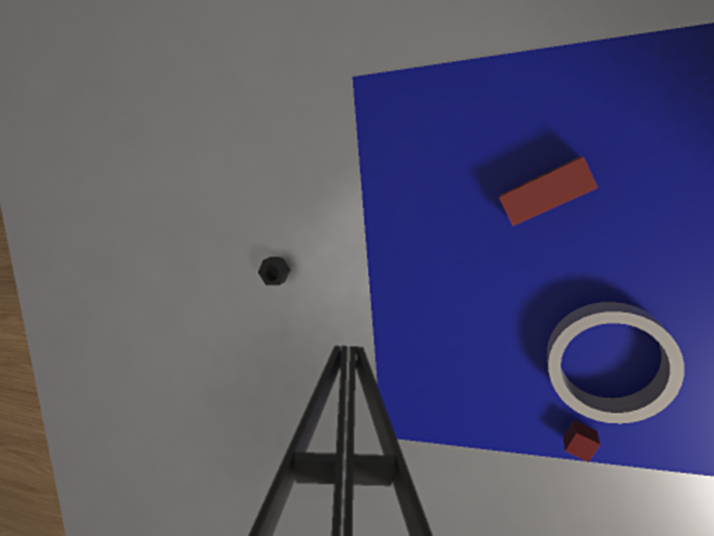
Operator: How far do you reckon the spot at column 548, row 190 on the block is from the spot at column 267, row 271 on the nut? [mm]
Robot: About 268 mm.
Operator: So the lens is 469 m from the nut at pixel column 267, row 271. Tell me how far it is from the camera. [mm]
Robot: That 469 m doesn't fit this picture. I'd estimate 469 mm.
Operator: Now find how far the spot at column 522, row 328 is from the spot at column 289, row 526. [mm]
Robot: About 365 mm.
